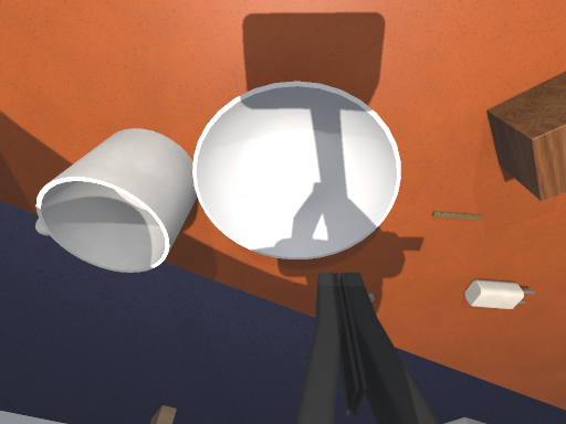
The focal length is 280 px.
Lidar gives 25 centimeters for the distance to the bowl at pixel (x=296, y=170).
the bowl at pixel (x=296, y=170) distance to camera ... 25 centimeters
